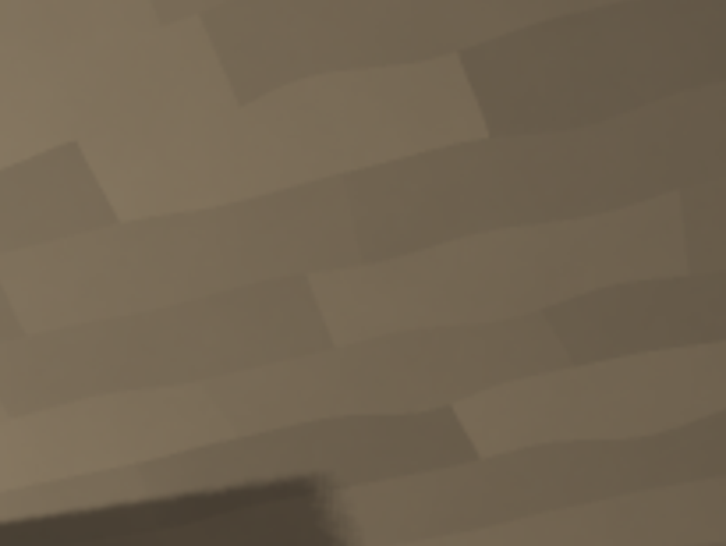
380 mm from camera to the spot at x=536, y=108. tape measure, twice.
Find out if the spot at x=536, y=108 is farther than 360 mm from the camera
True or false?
True.
